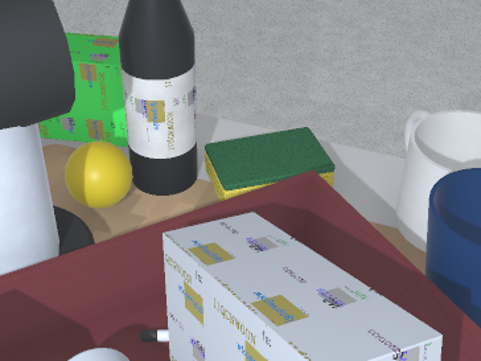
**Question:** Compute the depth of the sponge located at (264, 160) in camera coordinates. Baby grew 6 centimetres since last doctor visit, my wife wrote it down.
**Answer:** 63.3 centimetres

